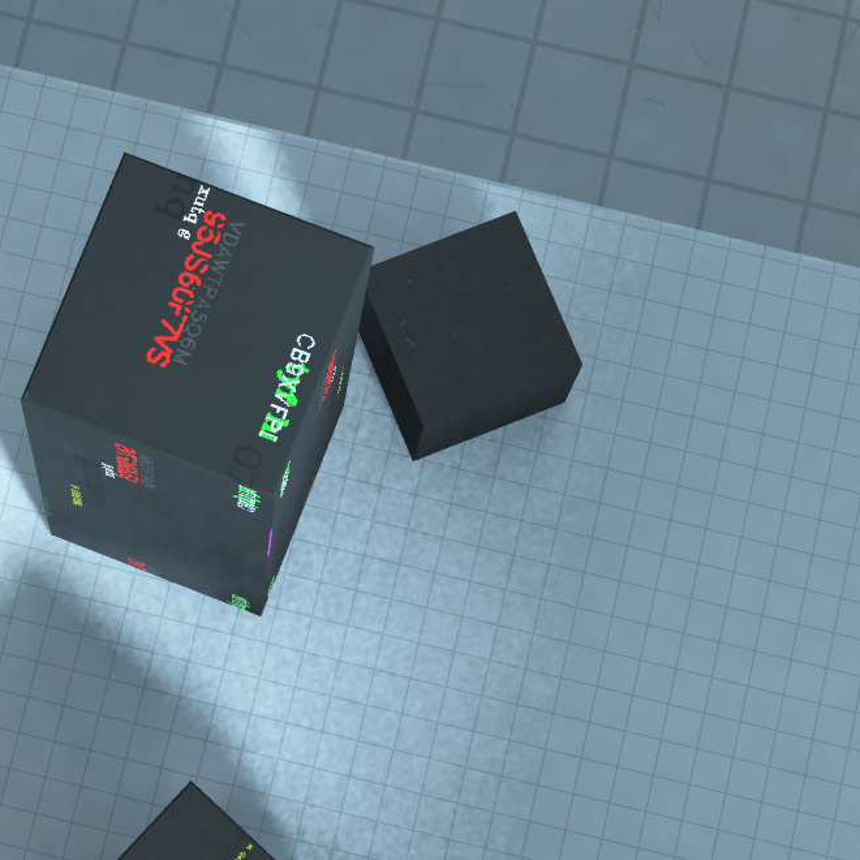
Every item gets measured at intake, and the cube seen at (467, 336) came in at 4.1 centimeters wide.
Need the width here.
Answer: 4.1 centimeters.
